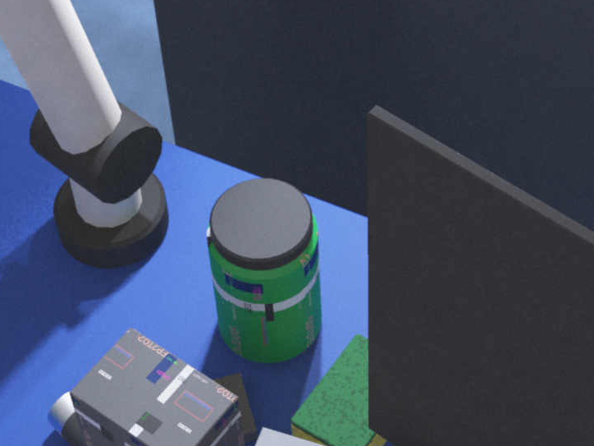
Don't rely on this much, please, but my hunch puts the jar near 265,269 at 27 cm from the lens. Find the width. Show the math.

Depth: about 119.8 cm
Edge pixels: (212, 273), (319, 267)
Size in the image = sqrt((319 - 212)^2 + (273 - 267)^2) = 107 px
Focal length: about 1580 px
Real size = depth * size in the image / focal length = 119.8 * 107 / 1580 = 8.1 cm
